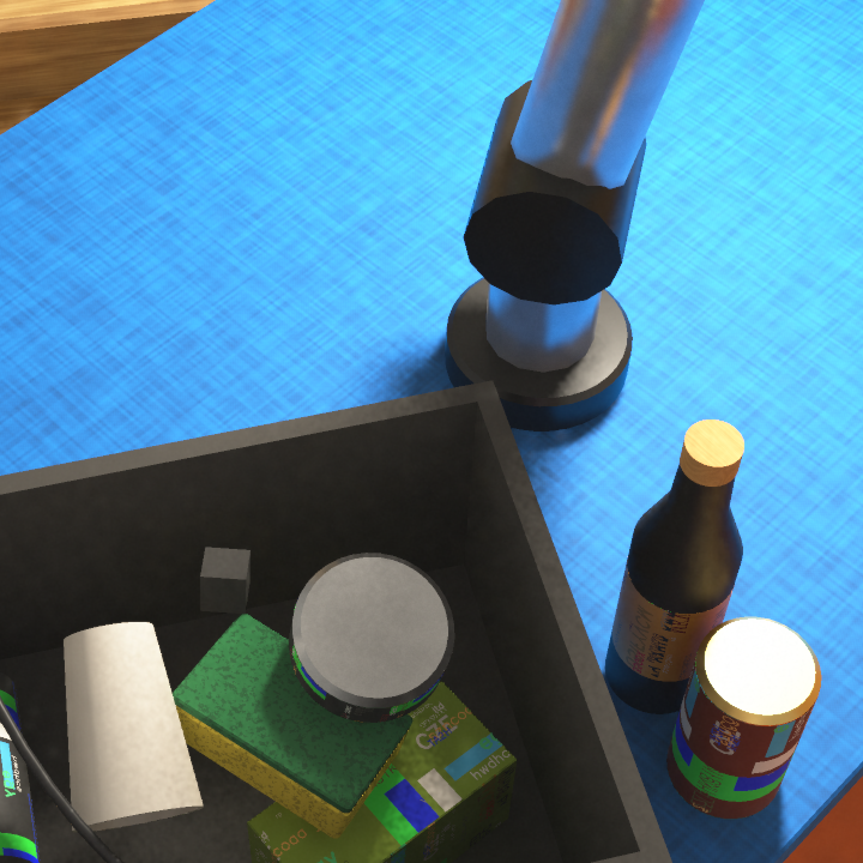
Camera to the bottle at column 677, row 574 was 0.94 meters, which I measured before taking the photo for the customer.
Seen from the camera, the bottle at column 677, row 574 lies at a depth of 0.94 meters.
